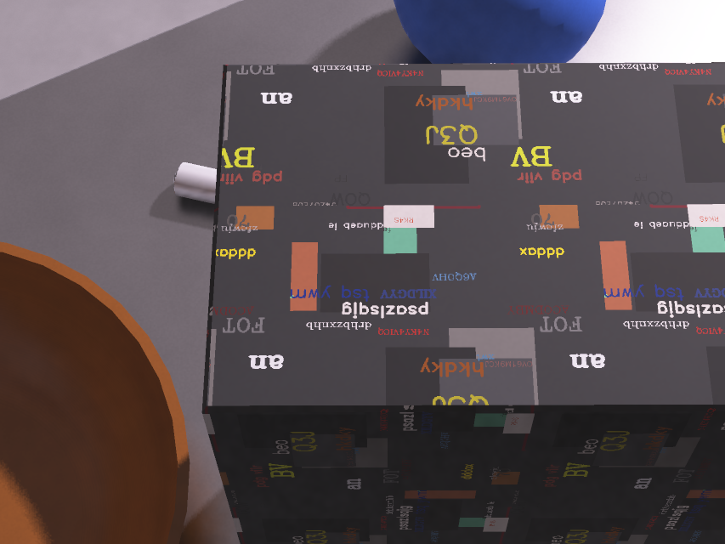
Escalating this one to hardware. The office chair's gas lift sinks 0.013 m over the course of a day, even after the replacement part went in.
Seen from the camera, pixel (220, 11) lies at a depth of 0.468 m.
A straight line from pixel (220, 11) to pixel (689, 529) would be 0.267 m long.
